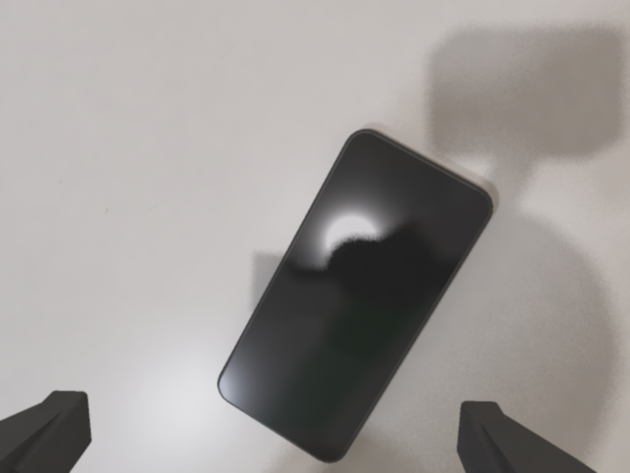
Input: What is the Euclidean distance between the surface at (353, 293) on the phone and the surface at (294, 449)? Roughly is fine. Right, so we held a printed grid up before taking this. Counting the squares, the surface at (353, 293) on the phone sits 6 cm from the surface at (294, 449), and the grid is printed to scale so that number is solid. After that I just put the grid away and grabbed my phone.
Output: 6 cm
